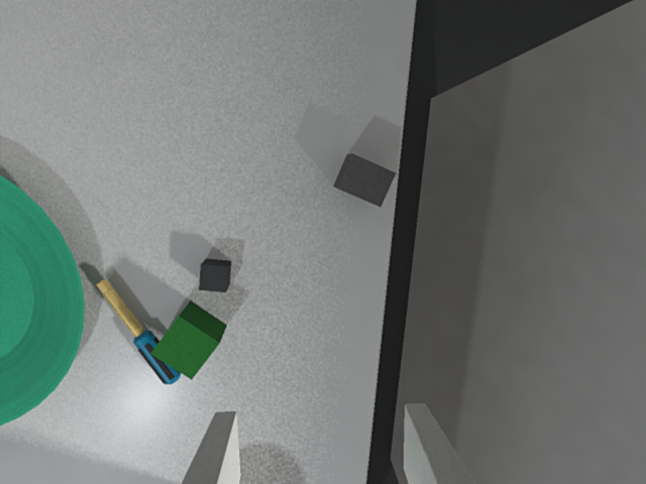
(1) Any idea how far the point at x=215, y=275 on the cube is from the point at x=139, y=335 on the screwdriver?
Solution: about 8.7 cm
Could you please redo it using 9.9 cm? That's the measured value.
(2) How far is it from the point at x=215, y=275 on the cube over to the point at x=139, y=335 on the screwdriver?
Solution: 9.9 cm
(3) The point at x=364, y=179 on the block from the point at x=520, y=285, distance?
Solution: about 54.8 cm
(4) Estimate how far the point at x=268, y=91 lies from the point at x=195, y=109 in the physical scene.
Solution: about 7.1 cm
